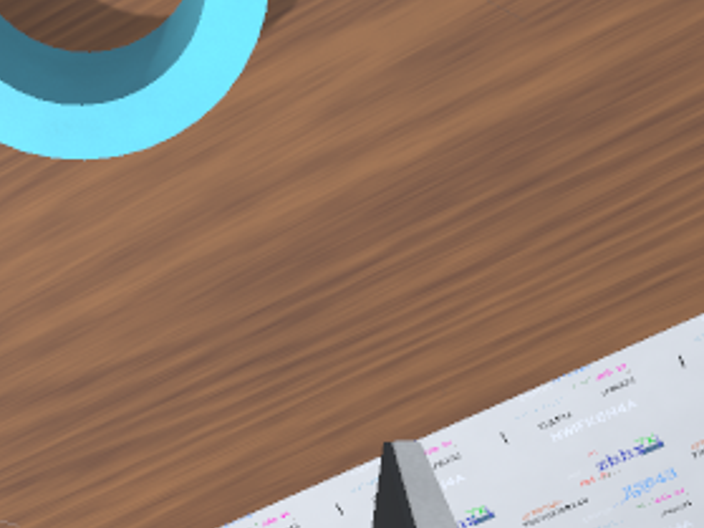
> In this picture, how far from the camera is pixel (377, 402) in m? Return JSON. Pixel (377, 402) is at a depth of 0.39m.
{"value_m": 0.39}
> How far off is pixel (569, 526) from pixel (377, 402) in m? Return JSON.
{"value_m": 0.914}
